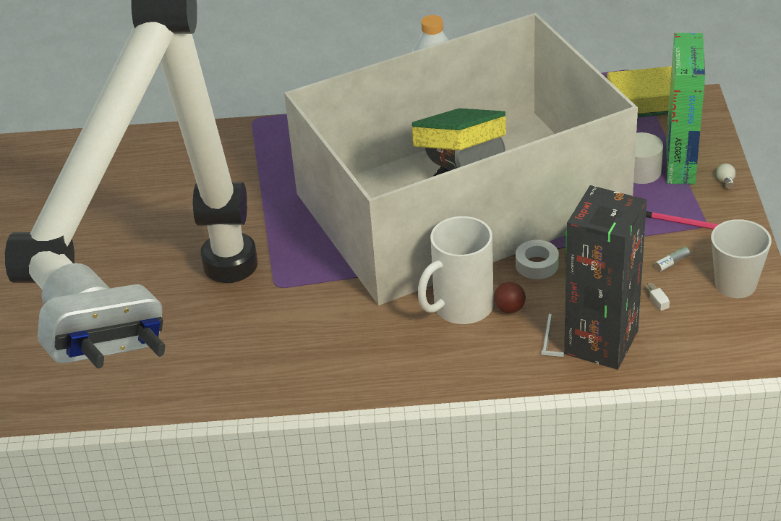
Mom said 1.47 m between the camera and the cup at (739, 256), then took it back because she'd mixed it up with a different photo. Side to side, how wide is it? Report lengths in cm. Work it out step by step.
Distance ≈ 190.8 cm
Edges: (713, 260), (766, 256)
Span in the image = √((766 - 713)² + (260 - 256)²) = 53 px
Focal length ≈ 1540 px
True span = distance · span in the image / focal length = 190.8 · 53 / 1540 = 6.6 cm
